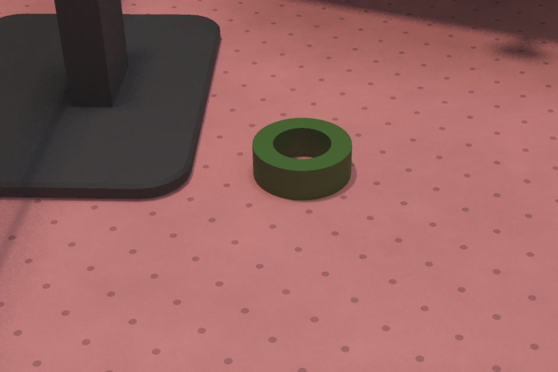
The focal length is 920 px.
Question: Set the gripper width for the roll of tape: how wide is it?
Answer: 5.3 centimeters

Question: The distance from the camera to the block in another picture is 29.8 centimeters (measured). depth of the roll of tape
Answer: 48 centimeters

